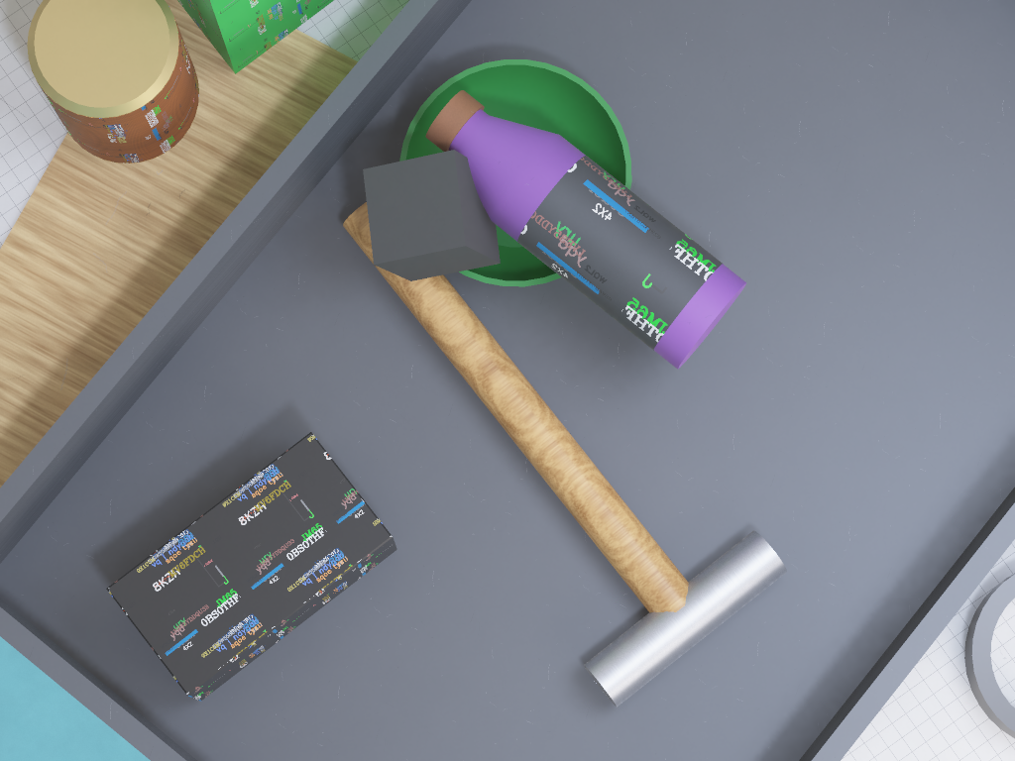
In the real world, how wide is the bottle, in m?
0.05
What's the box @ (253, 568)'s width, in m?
0.07
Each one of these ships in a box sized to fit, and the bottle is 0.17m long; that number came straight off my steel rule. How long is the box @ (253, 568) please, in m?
0.12
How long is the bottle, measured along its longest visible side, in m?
0.17
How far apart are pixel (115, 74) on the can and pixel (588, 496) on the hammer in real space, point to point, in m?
0.31
